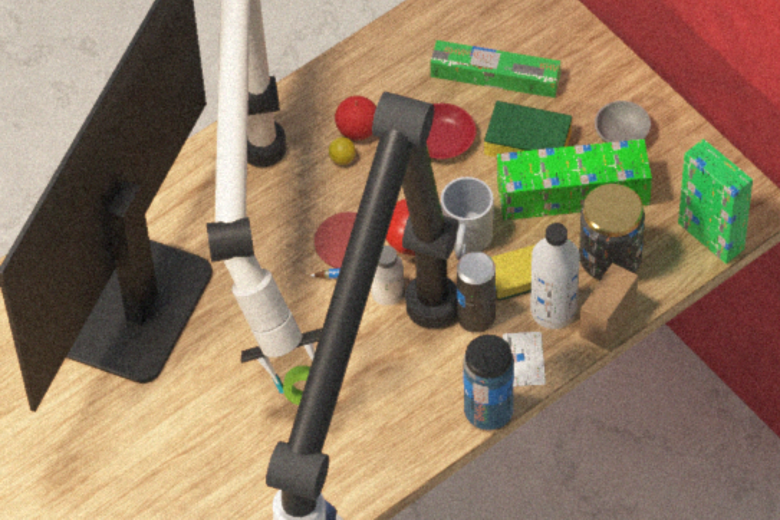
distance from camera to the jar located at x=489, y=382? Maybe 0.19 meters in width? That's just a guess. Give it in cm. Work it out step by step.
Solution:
True span: about 6.5 cm
Opposite edges: (464, 382), (513, 382)
Apparent span = 513 - 464 = 49 px
Focal length: about 3040 px
Depth = focal length * true span / apparent span = 3040 * 6.5 / 49 = 403.3 cm
